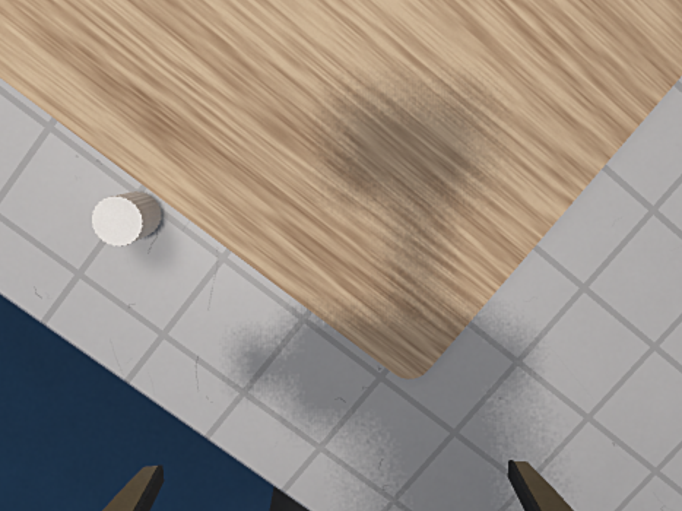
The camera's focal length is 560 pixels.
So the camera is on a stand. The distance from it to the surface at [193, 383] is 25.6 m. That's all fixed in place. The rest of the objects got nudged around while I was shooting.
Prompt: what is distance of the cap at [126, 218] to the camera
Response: 21.7 centimeters.

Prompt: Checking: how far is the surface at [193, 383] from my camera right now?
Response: About 25.6 centimeters, going by the photo. Is 25.6 m a typo?

